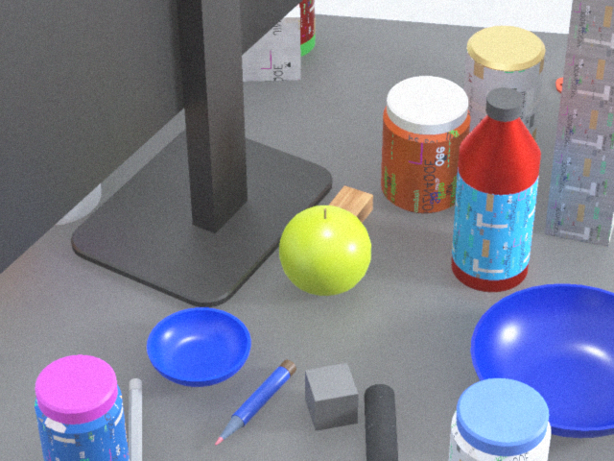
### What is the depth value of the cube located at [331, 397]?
Around 1266 mm

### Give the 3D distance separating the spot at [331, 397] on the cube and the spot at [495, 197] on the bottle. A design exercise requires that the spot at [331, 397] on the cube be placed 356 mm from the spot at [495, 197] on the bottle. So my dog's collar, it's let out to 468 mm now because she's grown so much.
Around 224 mm

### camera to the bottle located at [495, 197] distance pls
Around 1338 mm

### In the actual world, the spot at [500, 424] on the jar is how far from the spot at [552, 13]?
Around 2248 mm

